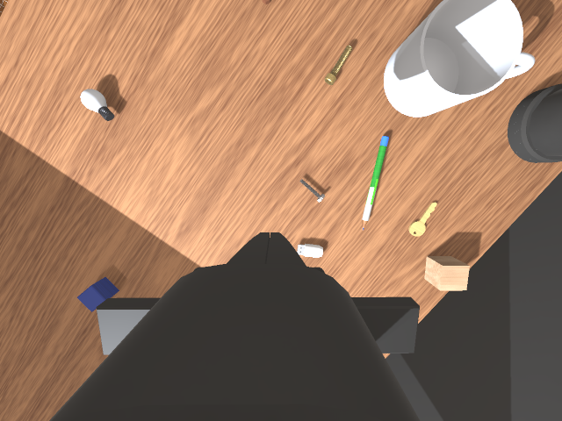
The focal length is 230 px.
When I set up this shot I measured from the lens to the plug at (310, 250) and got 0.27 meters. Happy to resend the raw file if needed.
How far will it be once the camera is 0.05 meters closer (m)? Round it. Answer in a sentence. It works out to 0.22 meters.
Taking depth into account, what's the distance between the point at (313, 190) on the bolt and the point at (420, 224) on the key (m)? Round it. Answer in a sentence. From the point at (313, 190) on the bolt to the point at (420, 224) on the key it is 0.13 meters.
